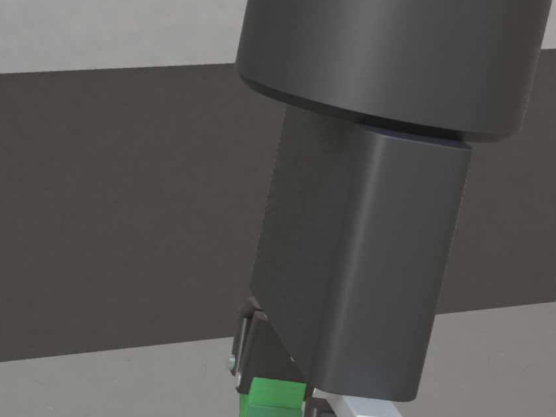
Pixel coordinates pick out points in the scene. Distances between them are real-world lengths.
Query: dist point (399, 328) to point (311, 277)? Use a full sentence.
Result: The distance from point (399, 328) to point (311, 277) is 2.7 cm.
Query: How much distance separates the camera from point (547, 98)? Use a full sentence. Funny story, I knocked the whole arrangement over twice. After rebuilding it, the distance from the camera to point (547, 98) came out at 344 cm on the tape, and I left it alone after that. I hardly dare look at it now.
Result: Measured from the camera, point (547, 98) is 344 cm away.
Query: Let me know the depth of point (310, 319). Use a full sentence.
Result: The camera is separated from point (310, 319) by 34.7 cm.
